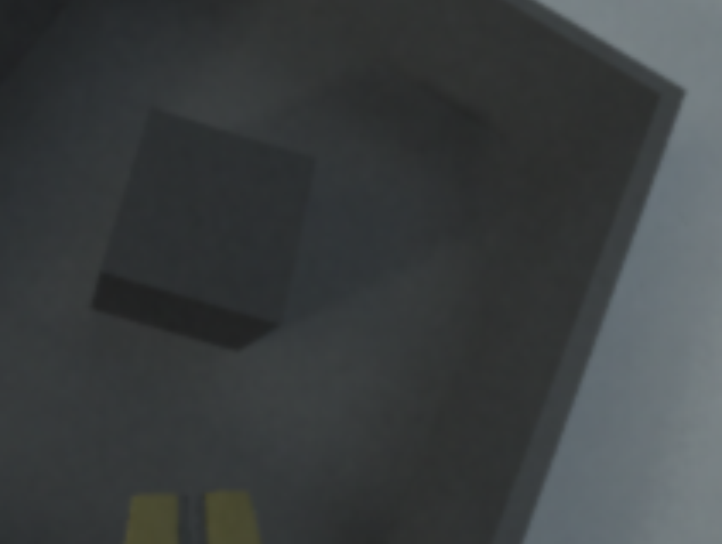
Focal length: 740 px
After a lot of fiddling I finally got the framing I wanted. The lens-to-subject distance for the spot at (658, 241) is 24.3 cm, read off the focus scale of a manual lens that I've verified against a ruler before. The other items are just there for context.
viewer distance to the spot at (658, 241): 24.3 cm
